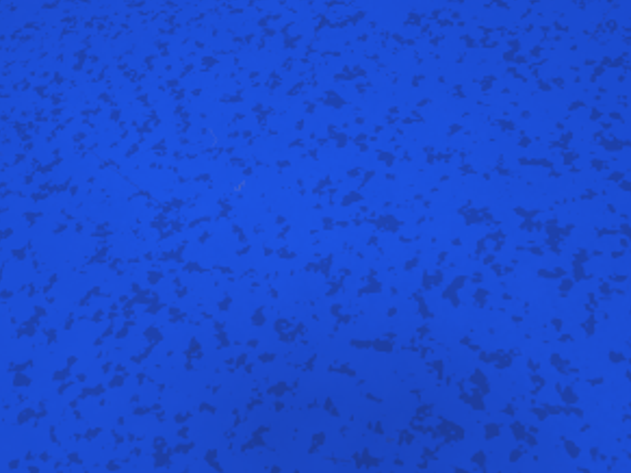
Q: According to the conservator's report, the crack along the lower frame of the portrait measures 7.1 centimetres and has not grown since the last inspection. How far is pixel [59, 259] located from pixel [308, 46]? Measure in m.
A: 0.081
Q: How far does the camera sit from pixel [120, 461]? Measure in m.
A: 0.131
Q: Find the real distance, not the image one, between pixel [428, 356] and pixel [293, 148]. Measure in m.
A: 0.06
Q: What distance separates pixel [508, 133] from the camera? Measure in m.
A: 0.163
